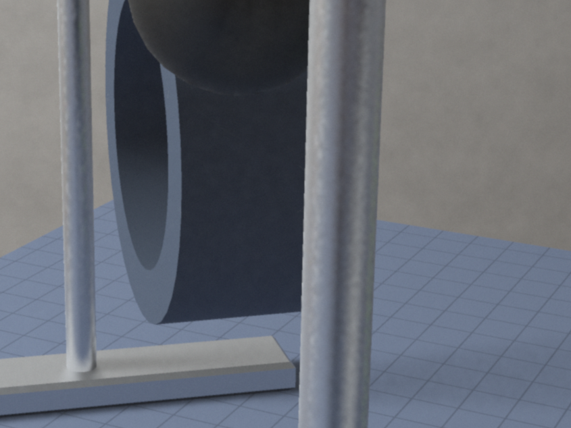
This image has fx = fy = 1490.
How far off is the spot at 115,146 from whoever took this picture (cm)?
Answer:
about 44.2 centimeters
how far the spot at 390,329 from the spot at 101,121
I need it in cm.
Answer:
about 206.3 centimeters
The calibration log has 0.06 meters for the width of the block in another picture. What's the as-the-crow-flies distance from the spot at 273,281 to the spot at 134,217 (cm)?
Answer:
about 6.8 centimeters
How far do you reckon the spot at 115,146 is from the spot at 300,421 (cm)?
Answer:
about 21.5 centimeters
